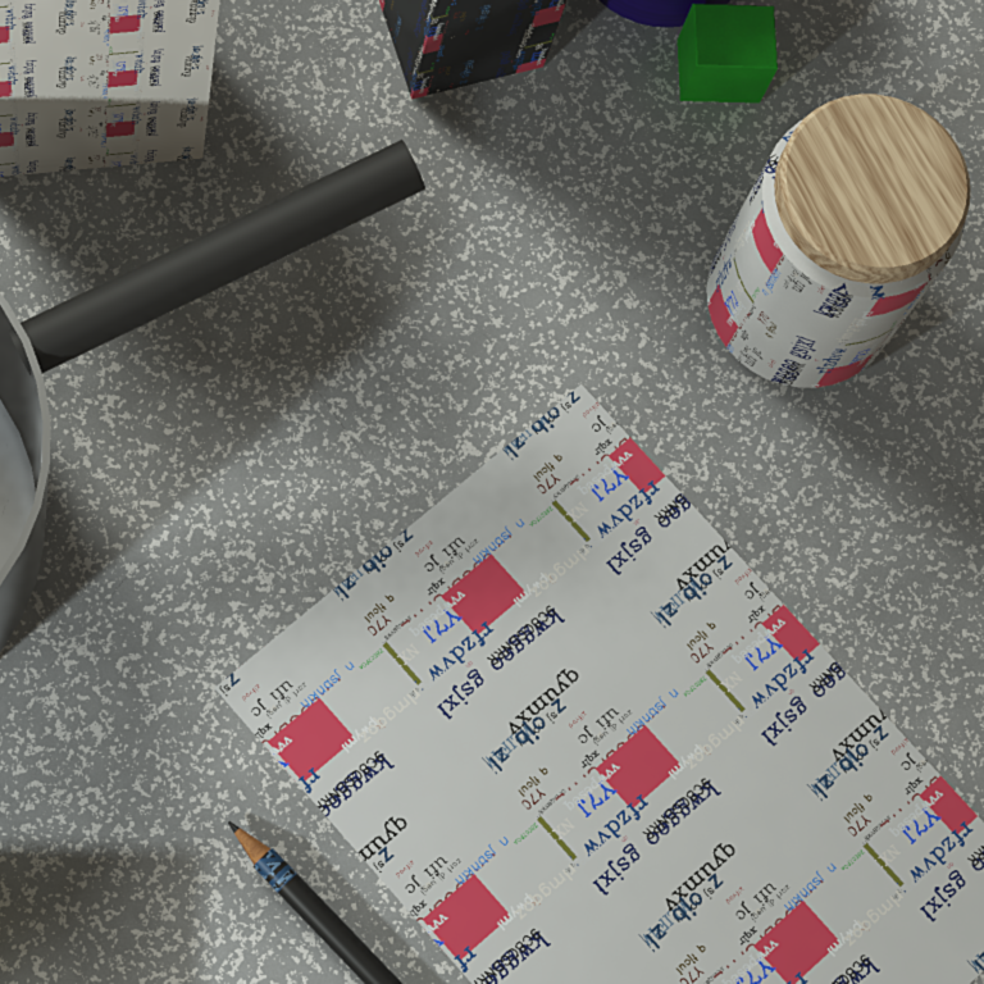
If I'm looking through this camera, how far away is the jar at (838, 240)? 1.22 m from the camera.
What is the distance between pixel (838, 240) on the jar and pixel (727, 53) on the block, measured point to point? ~0.16 m
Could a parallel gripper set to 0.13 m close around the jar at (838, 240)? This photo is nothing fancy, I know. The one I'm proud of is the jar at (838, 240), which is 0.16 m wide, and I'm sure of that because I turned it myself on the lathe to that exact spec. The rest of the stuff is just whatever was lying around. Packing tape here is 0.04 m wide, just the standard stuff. No.
